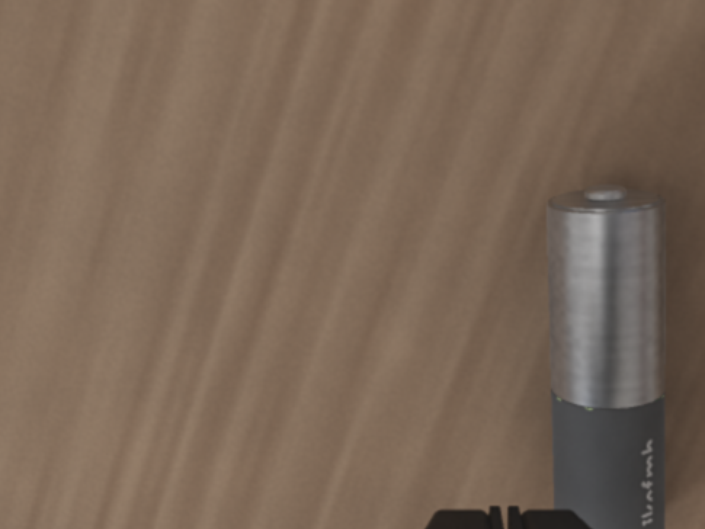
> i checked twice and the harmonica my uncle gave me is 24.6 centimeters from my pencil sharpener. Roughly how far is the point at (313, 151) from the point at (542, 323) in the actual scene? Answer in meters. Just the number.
0.038
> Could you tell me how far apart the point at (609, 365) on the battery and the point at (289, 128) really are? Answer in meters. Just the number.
0.05
